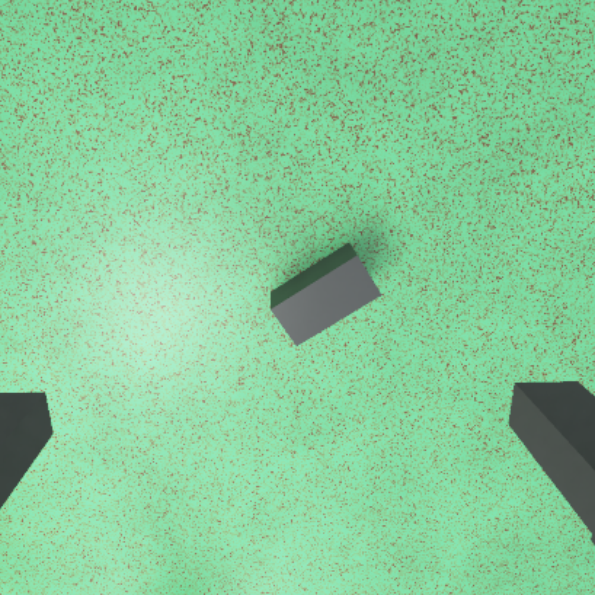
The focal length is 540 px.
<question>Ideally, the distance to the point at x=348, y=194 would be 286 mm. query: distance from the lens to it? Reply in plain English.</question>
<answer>Seen from the camera, the point at x=348, y=194 lies at a depth of 320 mm.</answer>
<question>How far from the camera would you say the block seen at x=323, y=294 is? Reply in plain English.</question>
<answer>The block seen at x=323, y=294 sits 304 mm from the camera.</answer>
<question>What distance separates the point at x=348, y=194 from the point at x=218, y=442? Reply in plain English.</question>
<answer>The 3D distance between the point at x=348, y=194 and the point at x=218, y=442 comes to 190 mm.</answer>
